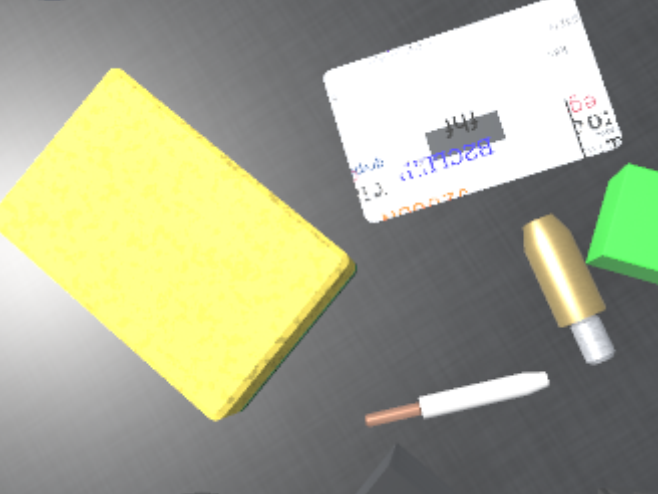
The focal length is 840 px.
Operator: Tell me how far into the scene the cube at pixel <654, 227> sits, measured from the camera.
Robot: Roughly 23.8 cm
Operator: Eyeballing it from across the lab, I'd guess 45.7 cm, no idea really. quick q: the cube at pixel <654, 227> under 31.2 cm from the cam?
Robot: Yep
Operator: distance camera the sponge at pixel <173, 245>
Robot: Roughly 25 cm
